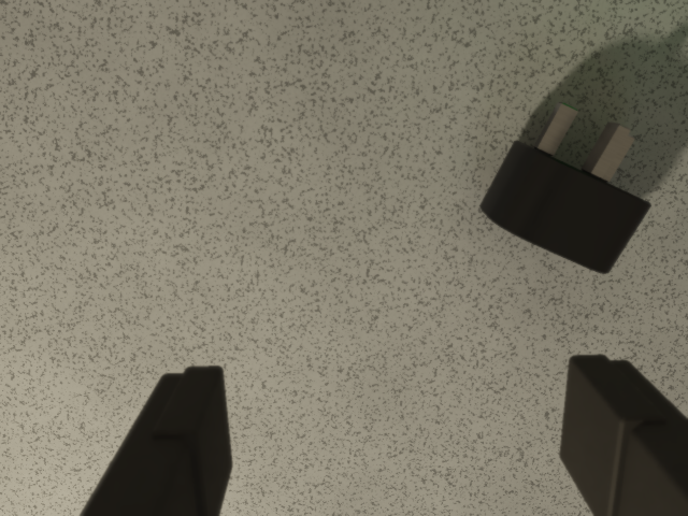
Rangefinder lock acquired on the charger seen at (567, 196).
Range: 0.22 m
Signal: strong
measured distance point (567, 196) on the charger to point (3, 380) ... 0.286 m
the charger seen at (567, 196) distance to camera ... 0.22 m
